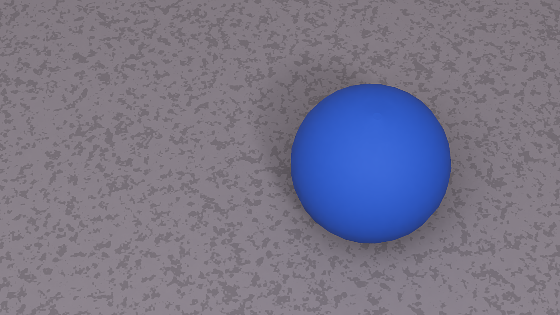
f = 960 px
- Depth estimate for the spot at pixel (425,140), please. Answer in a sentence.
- It's about 31.9 centimeters away.
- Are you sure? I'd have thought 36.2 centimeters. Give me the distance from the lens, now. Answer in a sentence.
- It's about 31.9 centimeters away.
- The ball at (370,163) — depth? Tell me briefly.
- 31.2 centimeters.
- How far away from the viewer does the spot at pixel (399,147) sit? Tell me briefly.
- 31.3 centimeters or so.
